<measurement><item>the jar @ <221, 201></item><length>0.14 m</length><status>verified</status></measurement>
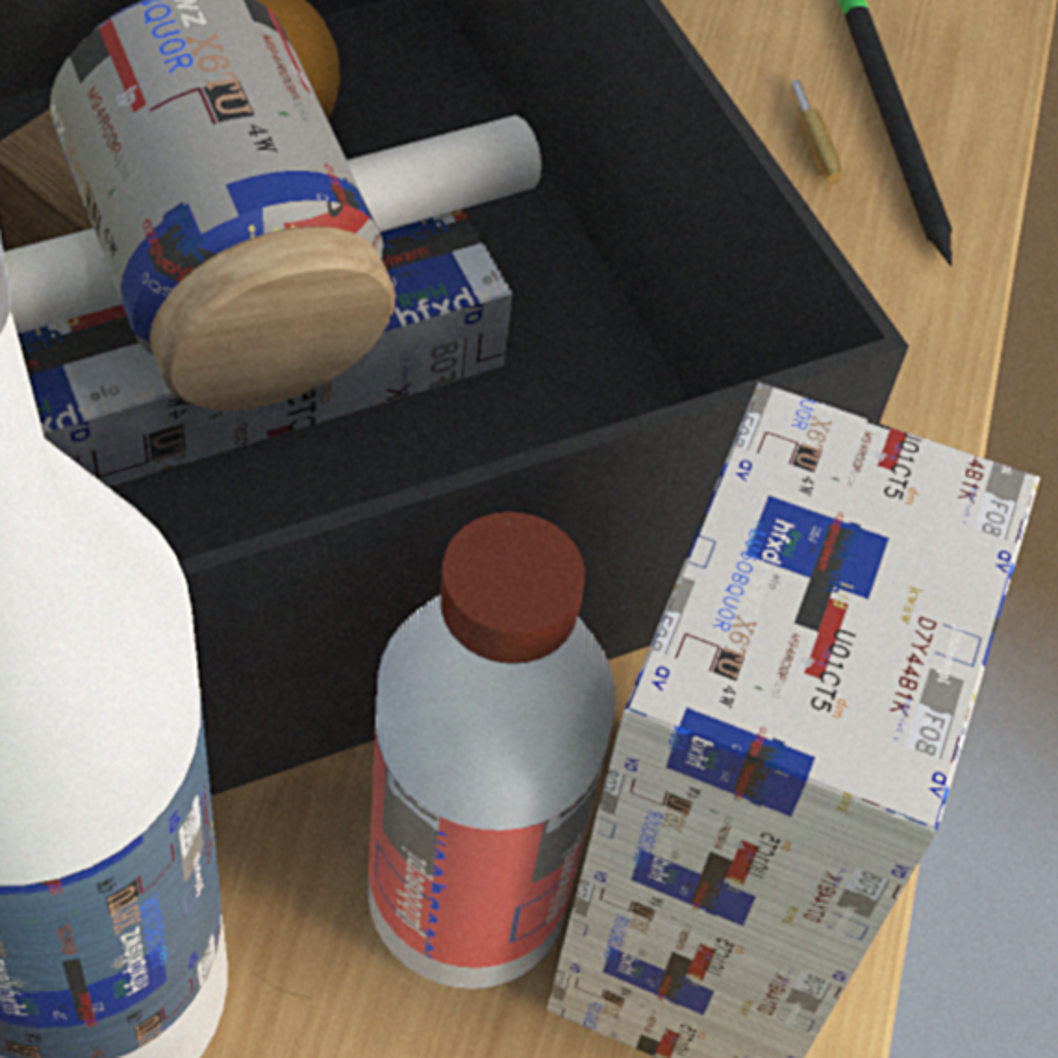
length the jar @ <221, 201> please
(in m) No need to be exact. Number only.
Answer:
0.14
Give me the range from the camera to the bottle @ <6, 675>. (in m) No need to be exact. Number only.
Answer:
0.39
